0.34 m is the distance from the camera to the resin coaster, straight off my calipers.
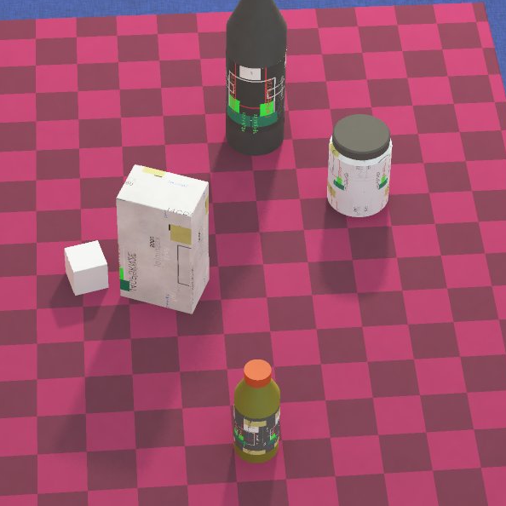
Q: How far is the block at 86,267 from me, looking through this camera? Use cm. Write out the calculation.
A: Actual size: about 4.9 cm
Endpoints: (66, 272), (106, 263)
Apparent size = sqrt((106 - 66)^2 + (272 - 263)^2) = 41 px
Focal length: about 2180 px
Depth = focal length * actual size / apparent size = 2180 * 4.9 / 41 = 260.5 cm
